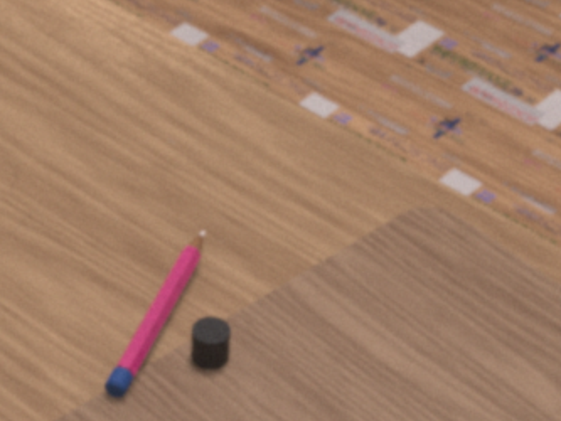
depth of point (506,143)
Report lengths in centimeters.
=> 219.5
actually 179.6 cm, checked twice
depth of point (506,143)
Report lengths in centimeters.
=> 179.6
